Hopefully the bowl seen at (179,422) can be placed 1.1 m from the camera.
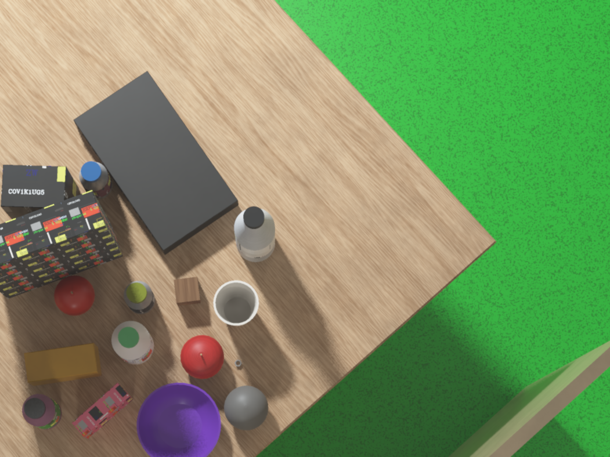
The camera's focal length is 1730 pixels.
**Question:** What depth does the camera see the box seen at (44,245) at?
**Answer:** Approximately 2.37 m

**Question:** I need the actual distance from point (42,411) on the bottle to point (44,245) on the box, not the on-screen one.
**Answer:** Approximately 0.27 m

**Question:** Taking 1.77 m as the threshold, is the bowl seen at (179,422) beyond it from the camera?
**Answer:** Yes

